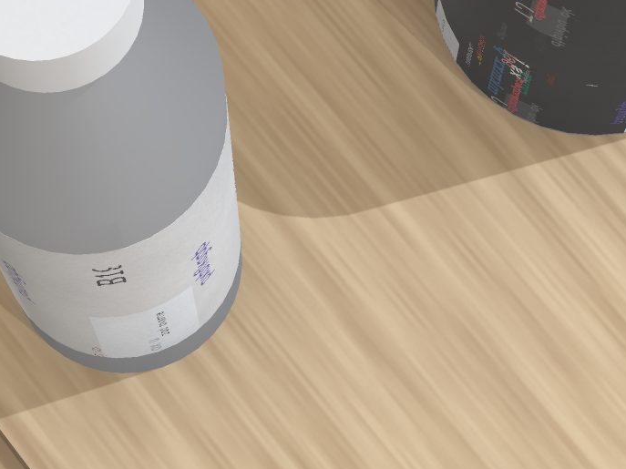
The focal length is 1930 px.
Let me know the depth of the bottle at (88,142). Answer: ~12.4 inches
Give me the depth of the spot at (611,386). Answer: ~17.1 inches
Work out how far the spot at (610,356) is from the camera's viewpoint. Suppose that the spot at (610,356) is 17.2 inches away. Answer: 17.2 inches
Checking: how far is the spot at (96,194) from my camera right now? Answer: ~12.8 inches
